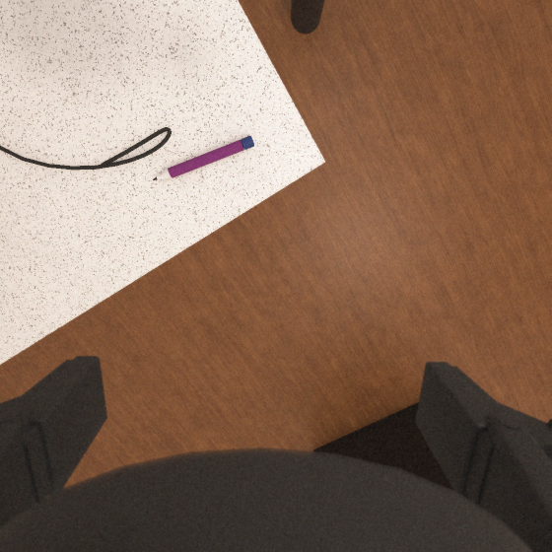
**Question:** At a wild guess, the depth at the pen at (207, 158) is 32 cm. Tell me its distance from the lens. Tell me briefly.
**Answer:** Close to 34.2 cm.

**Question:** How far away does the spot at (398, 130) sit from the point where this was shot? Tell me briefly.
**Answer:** Maybe 117.5 cm.

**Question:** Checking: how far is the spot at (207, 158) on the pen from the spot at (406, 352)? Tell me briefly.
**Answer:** Somewhere around 130.9 cm.

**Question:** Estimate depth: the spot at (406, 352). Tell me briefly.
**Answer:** Maybe 143.2 cm.

